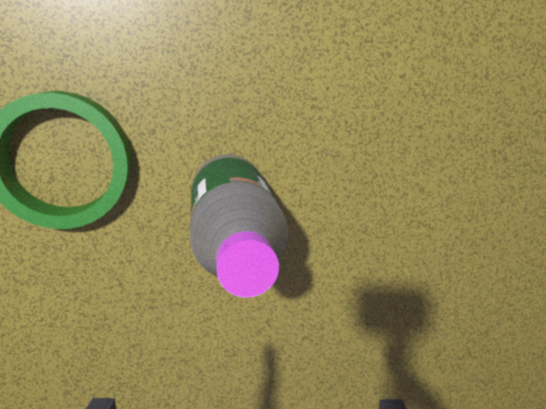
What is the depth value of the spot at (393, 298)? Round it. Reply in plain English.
About 0.44m.
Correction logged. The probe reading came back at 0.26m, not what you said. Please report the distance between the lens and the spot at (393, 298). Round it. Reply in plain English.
From what you told me, 0.26m.
